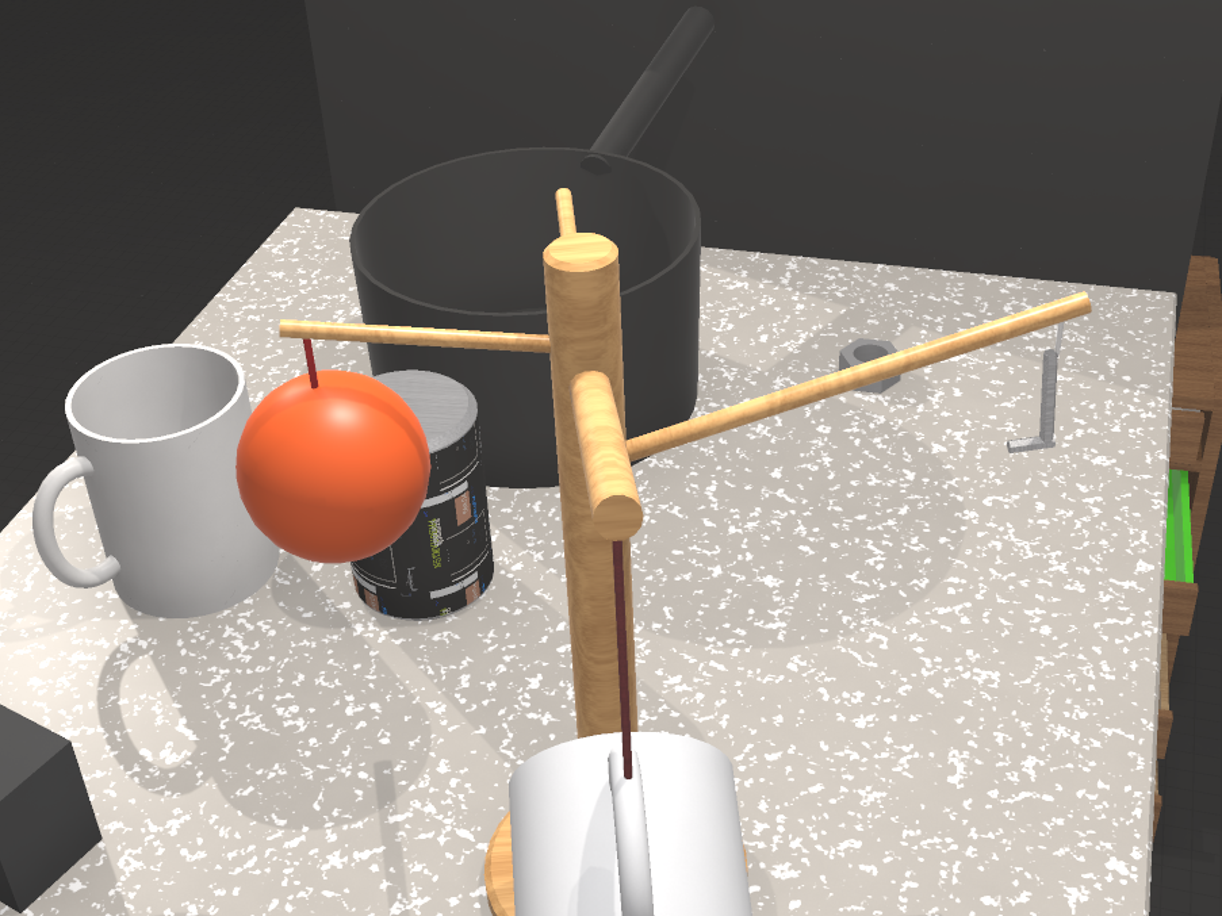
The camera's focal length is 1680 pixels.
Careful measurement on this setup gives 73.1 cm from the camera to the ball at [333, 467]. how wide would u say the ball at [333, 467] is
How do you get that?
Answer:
Depth = 73.1 cm (as stated)
Endpoints: (264, 398), (401, 534)
Size in pixels = √((401 - 264)² + (534 - 398)²) = 193 px
Physical size = depth · size in pixels / focal length = 73.1 · 193 / 1680 = 8.4 cm
